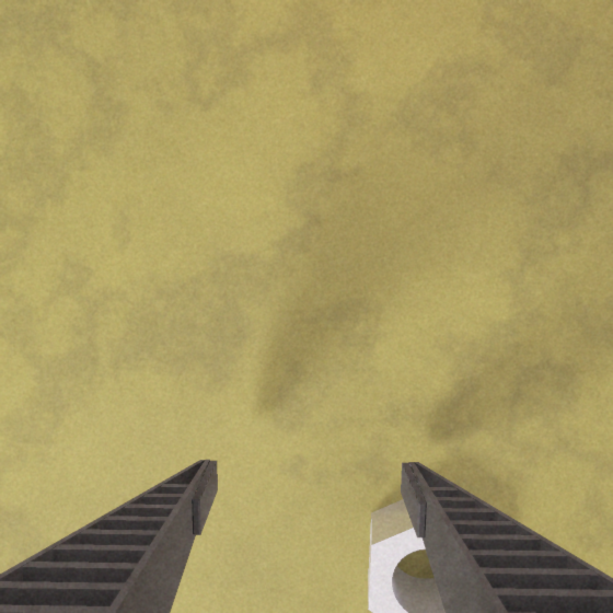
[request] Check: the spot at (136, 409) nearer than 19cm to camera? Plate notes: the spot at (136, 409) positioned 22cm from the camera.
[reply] no
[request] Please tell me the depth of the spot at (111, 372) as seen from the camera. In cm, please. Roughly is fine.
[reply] 22cm
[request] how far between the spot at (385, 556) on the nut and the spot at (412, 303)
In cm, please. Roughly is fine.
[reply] 11cm
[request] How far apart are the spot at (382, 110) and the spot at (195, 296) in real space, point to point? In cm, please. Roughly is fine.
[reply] 12cm
